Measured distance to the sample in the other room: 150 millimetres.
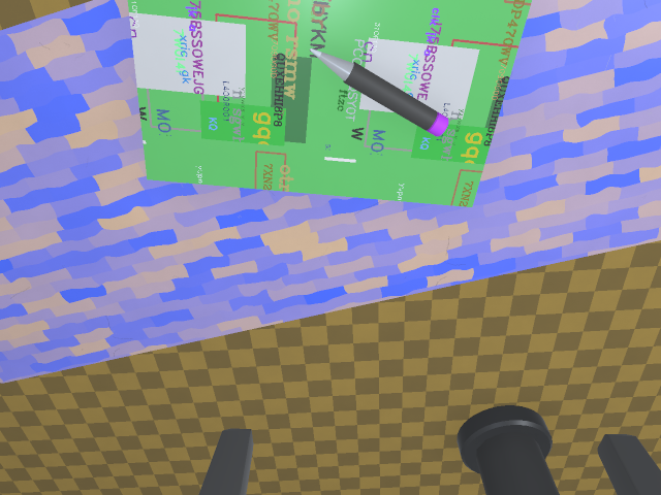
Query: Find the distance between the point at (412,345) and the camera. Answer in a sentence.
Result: The point at (412,345) has a depth from the camera of 438 millimetres.
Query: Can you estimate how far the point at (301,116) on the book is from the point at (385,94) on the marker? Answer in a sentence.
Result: The 3D distance between the point at (385,94) on the marker and the point at (301,116) on the book comes to 54 millimetres.
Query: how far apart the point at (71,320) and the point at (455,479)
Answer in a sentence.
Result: From the point at (71,320) to the point at (455,479) it is 428 millimetres.
